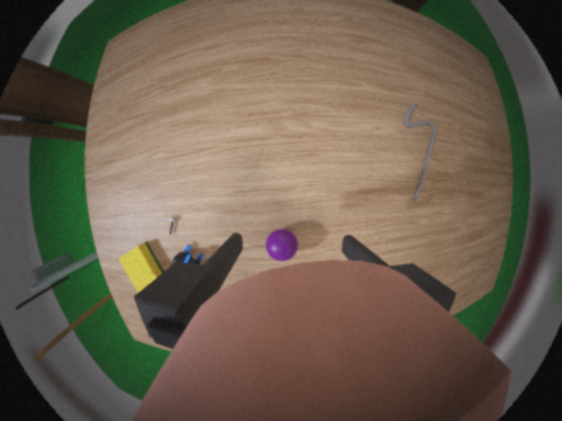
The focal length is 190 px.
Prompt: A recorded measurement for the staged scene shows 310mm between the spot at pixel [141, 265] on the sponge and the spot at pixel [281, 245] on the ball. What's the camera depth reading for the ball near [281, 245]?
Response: approximately 285mm

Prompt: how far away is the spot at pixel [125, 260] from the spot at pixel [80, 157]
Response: approximately 2787mm

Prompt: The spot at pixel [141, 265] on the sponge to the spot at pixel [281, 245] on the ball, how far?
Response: 310mm

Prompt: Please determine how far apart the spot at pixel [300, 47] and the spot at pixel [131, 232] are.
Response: approximately 548mm

